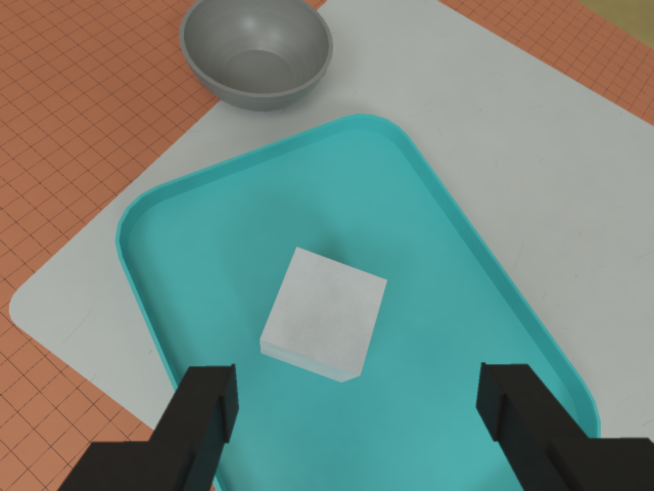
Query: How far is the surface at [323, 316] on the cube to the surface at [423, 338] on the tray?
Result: ~86mm
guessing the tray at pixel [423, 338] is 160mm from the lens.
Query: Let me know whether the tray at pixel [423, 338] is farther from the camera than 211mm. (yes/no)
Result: yes
